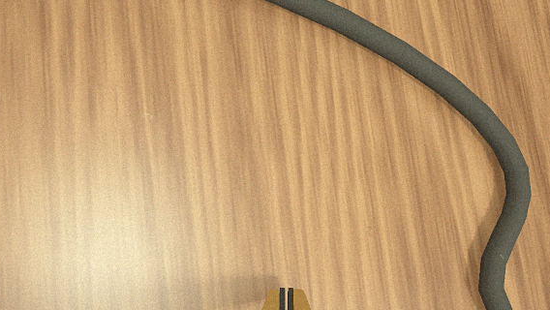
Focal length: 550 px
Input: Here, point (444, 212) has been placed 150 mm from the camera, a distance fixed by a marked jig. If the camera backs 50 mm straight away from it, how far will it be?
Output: 200 mm
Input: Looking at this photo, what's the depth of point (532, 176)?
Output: Approx. 162 mm
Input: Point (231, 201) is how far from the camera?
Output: Approx. 132 mm
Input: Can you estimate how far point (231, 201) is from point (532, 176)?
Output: Approx. 91 mm
